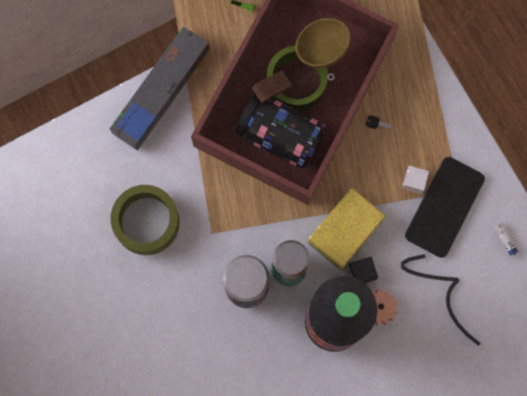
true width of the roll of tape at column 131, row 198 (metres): 0.1
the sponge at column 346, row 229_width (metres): 0.07
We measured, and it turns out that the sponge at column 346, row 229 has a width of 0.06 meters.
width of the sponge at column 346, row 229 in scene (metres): 0.06
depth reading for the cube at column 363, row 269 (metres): 1.68
